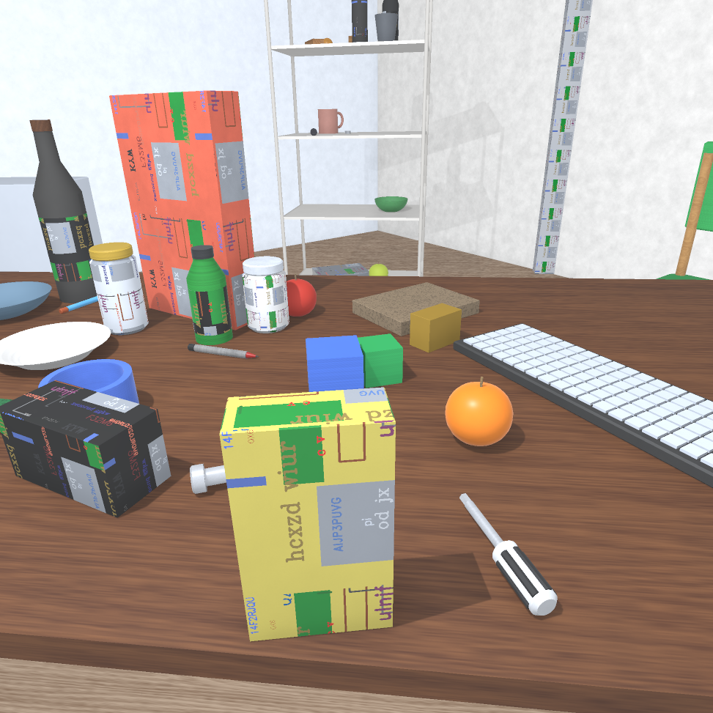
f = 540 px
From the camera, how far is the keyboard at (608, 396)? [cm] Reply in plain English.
Approximately 58.7 cm.
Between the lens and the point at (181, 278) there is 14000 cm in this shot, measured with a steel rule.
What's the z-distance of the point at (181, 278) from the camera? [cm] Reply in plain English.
It looks closer to 85.3 cm, so I'd double-check that 14000 cm.
